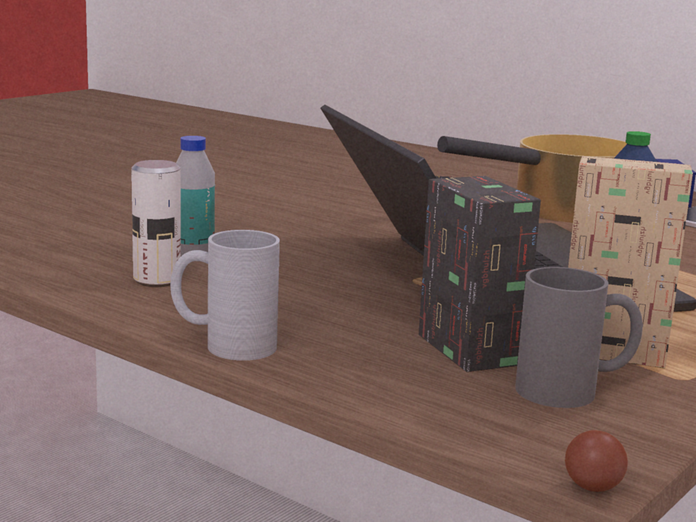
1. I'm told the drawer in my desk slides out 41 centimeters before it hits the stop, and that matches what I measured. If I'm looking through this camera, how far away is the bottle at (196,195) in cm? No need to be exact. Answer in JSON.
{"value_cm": 129}
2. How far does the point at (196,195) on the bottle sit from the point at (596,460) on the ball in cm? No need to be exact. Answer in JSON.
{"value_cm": 66}
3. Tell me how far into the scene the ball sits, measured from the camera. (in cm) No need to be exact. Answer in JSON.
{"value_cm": 76}
